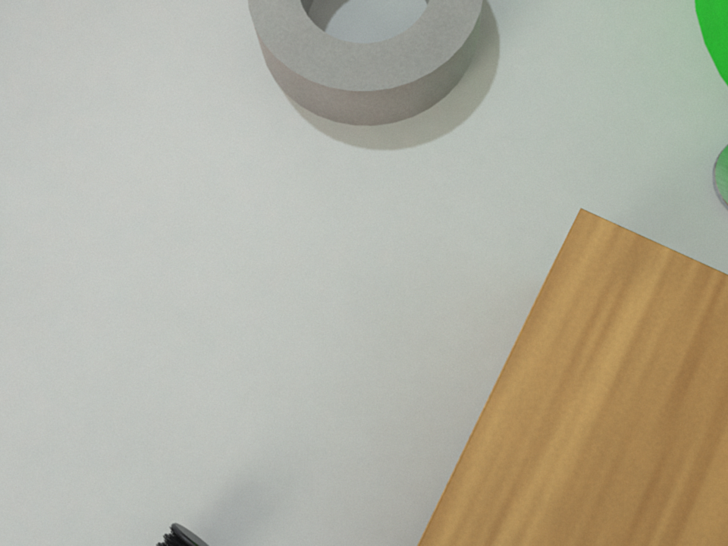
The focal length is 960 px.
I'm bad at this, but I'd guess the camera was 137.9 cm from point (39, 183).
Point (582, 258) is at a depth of 17.5 cm.
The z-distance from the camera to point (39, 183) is 23.9 cm.
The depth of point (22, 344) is 22.8 cm.
